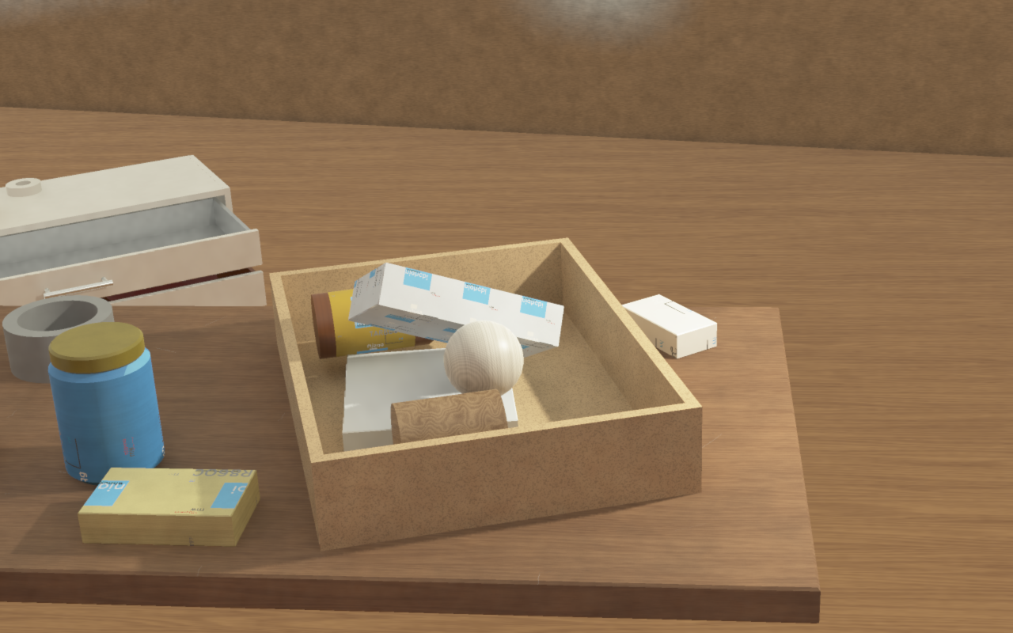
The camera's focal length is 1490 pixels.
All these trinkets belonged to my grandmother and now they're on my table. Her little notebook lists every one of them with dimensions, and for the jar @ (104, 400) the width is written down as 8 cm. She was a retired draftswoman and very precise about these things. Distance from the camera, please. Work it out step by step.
Real size ≈ 8.0 cm (as stated)
Edges: (55, 411), (155, 393)
Size in pixels = √((155 − 55)² + (411 − 393)²) = 102 px
Distance from the camera = focal length × real size / size in pixels = 1490 × 8.0 / 102 = 116.9 cm
